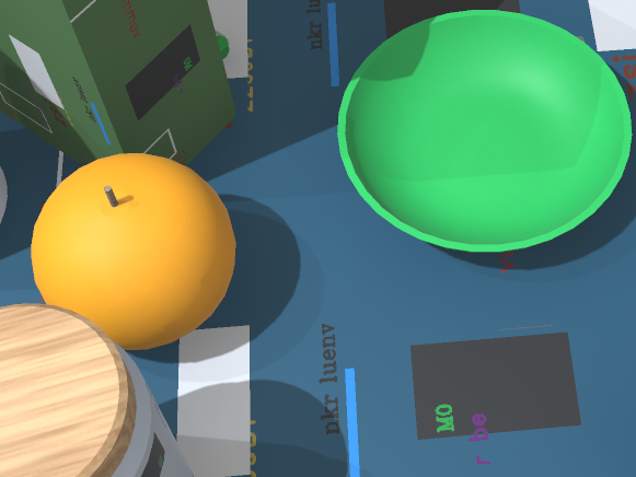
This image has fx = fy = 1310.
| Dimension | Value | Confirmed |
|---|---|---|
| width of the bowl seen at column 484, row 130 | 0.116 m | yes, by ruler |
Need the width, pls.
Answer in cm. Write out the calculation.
Actual span = 11.6 cm (your figure)
Answer: 11.6 cm
